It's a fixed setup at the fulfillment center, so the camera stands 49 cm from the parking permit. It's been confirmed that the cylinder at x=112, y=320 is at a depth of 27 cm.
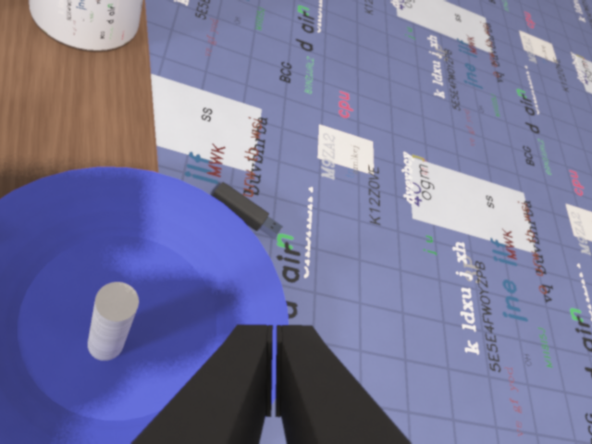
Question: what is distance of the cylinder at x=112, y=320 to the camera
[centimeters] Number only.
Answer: 27

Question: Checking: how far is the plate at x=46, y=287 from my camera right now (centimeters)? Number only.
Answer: 34

